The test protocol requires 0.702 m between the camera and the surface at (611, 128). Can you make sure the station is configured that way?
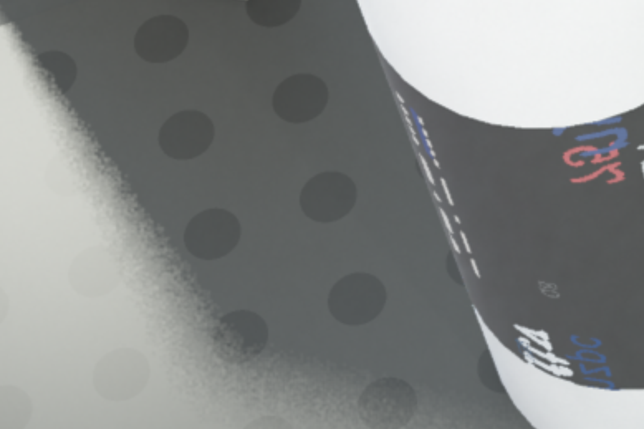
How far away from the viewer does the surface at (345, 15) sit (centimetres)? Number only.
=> 85.3
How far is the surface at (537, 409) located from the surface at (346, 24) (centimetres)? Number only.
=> 12.2
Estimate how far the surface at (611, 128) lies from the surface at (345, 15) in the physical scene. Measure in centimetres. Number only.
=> 20.8
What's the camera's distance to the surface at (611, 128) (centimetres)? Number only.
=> 65.3
